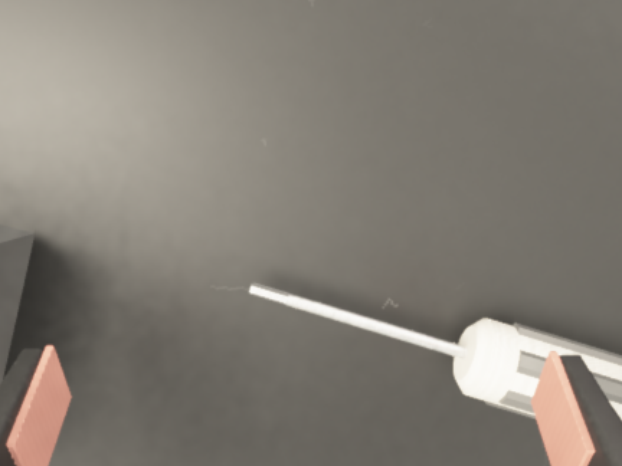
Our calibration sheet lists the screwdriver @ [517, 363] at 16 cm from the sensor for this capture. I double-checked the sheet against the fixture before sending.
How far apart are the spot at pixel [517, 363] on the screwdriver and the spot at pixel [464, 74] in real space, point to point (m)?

0.075 meters

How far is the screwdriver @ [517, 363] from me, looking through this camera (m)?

0.16 meters

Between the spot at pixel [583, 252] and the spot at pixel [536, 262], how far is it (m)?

0.013 meters

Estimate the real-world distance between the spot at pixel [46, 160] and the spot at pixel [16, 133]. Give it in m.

0.01 meters

